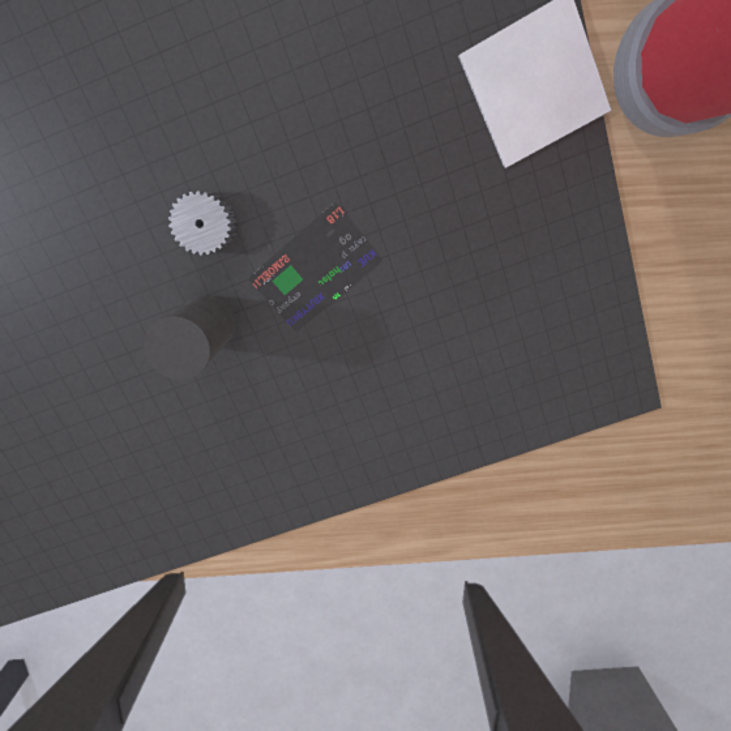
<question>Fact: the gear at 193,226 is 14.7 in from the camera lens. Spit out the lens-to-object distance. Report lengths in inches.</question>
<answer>14.7 in</answer>
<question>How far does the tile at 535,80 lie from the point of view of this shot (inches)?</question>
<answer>14.4 in</answer>
